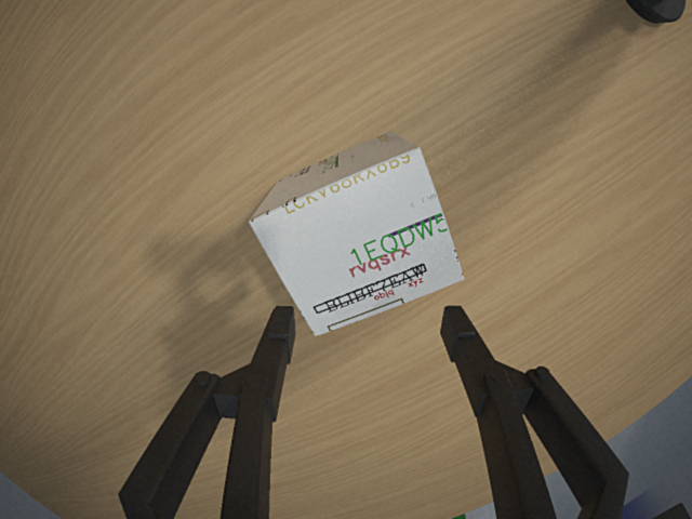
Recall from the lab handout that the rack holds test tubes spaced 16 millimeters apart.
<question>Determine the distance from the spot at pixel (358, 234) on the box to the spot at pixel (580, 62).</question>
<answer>Roughly 229 millimeters.</answer>
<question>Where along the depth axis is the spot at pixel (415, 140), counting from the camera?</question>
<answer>Roughly 233 millimeters.</answer>
